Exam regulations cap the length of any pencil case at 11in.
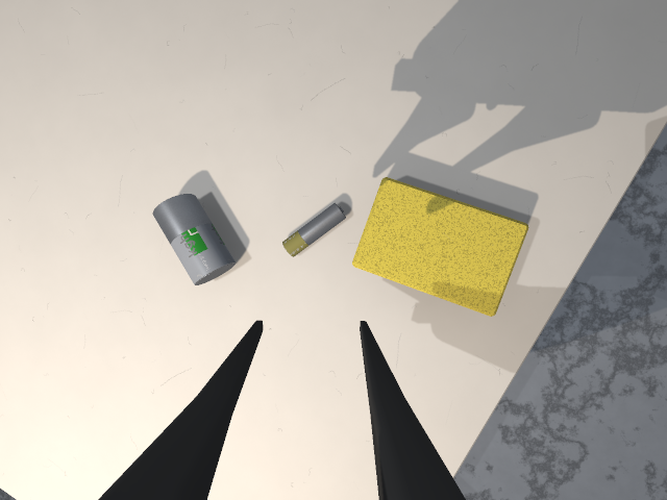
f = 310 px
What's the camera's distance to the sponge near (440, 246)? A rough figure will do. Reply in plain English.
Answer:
Estimated at 8in.
